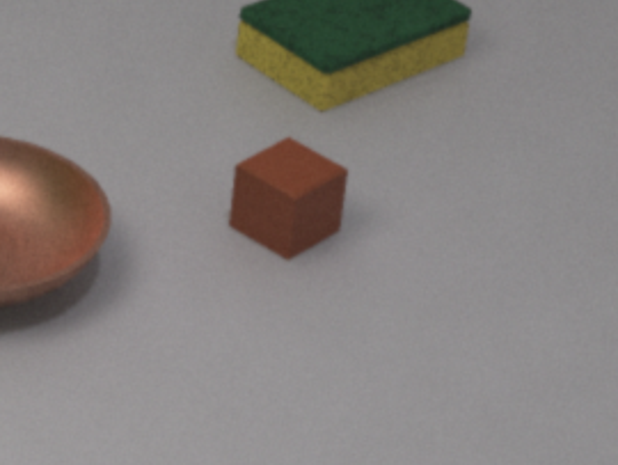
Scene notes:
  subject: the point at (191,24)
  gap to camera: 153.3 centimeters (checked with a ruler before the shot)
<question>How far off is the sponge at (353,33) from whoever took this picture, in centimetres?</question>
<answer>148.1 centimeters</answer>
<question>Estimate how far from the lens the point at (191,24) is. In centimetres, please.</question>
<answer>153.3 centimeters</answer>
